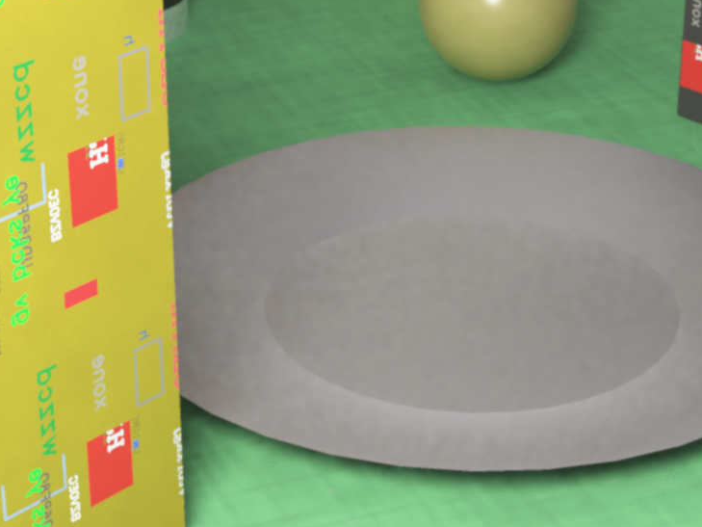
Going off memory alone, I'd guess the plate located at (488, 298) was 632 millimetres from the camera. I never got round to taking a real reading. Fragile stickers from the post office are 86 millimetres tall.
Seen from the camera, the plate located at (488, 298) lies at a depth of 767 millimetres.
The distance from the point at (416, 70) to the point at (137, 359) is 379 millimetres.
